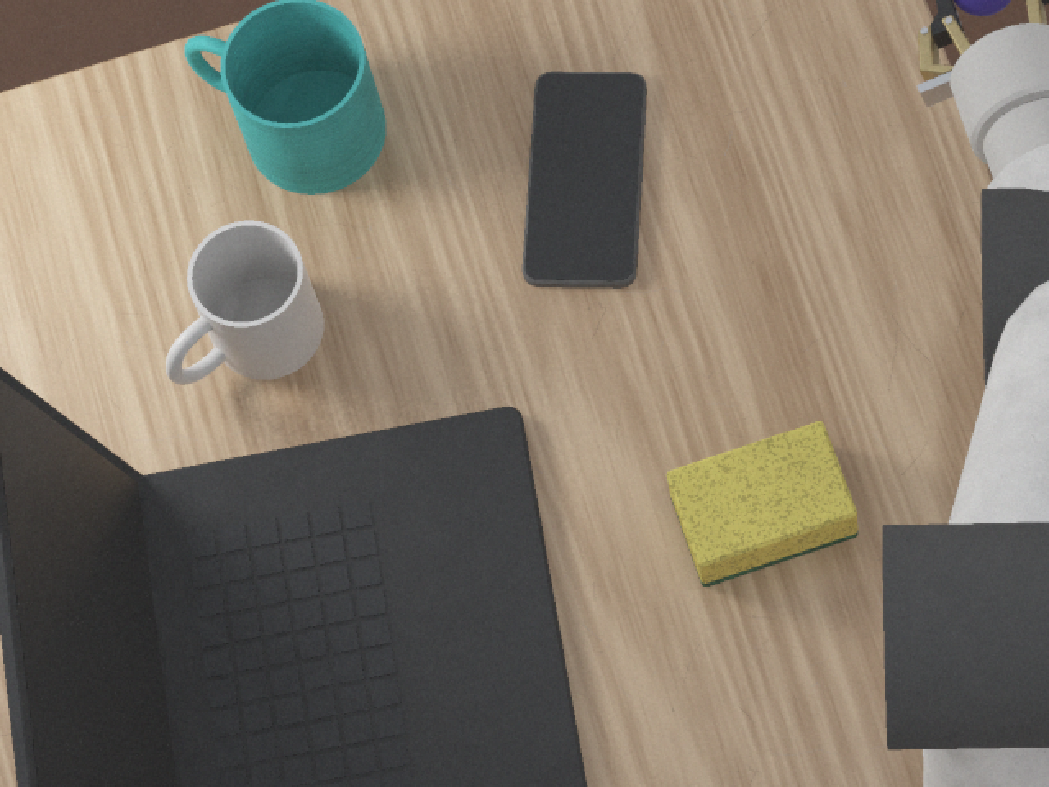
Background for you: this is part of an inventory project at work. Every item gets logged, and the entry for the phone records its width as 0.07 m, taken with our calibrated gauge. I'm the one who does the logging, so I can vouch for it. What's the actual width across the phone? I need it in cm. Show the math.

Actual span ≈ 7.0 cm (given)
So the width is 7.0 cm.
